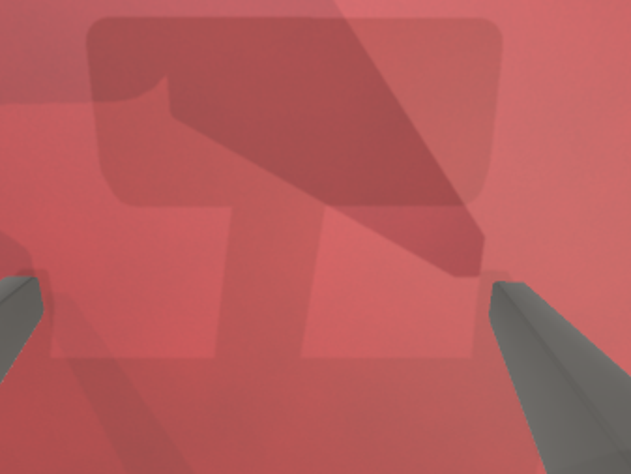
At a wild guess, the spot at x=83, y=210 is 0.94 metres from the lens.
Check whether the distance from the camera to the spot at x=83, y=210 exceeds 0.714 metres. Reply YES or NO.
NO
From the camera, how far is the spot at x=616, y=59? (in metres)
Close to 0.108 metres.
